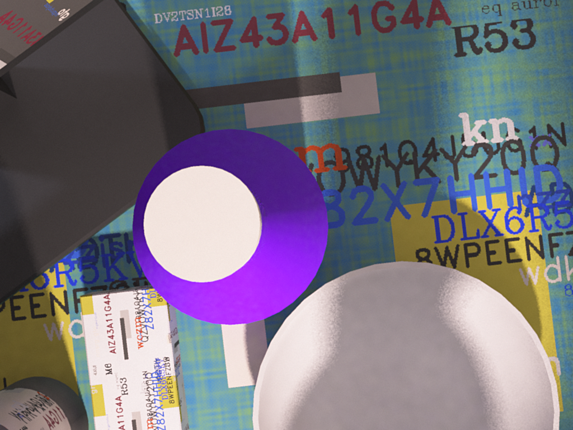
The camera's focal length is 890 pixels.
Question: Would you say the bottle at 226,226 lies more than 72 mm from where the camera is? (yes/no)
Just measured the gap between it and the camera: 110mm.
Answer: yes

